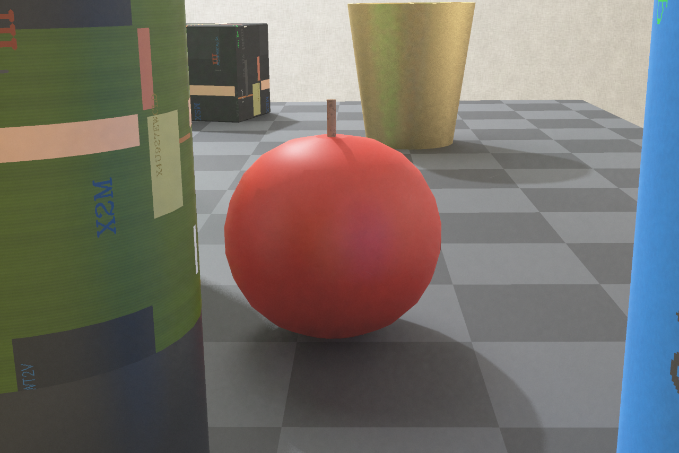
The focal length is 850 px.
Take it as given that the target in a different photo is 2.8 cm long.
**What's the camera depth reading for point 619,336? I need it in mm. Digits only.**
242

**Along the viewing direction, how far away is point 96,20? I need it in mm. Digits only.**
116

